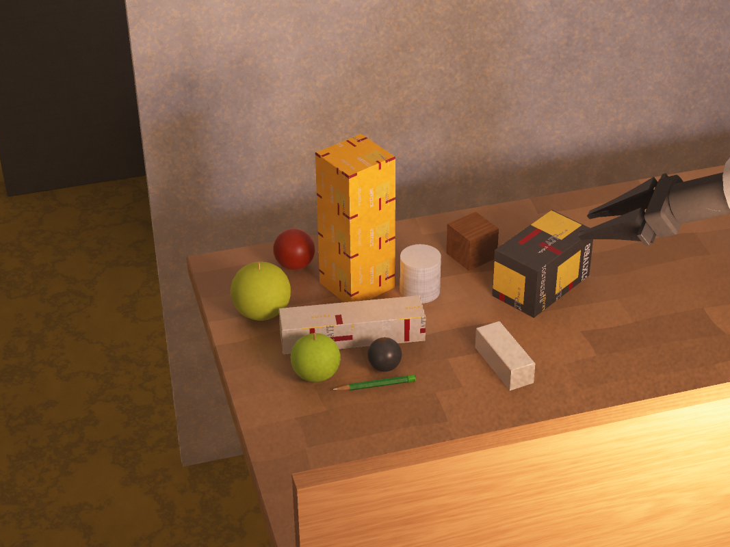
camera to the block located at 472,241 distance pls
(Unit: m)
The depth of the block located at 472,241 is 1.89 metres.
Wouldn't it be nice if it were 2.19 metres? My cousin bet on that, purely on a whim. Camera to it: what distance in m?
The block located at 472,241 is at a depth of 1.89 metres.
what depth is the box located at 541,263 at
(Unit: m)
The camera is separated from the box located at 541,263 by 1.8 metres.
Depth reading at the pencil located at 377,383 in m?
The pencil located at 377,383 is at a depth of 1.73 metres.
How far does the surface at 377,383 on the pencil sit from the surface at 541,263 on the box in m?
As the crow flies, the surface at 541,263 on the box to the surface at 377,383 on the pencil is 0.27 metres.
